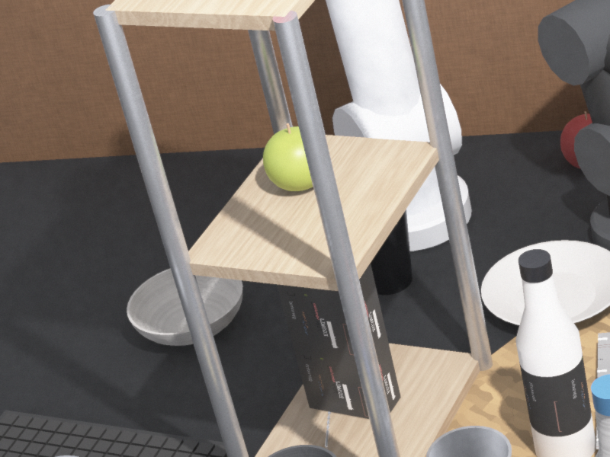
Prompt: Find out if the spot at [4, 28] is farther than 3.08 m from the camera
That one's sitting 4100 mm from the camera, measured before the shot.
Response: Yes

